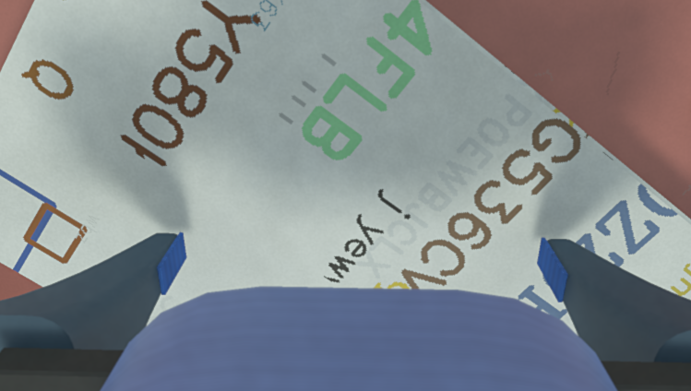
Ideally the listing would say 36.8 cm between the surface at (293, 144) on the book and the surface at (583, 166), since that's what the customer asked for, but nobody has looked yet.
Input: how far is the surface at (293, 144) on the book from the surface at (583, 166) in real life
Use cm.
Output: 7.4
